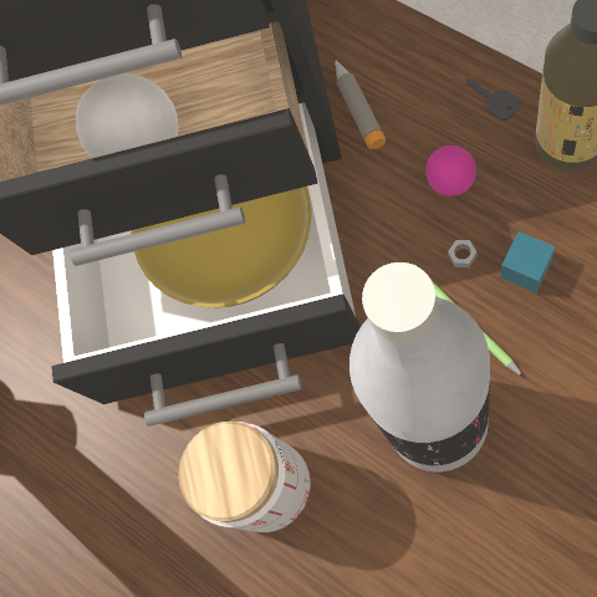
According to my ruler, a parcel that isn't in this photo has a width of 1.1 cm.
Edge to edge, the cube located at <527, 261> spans 3.1 cm.
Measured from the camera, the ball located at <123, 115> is 53.9 cm away.
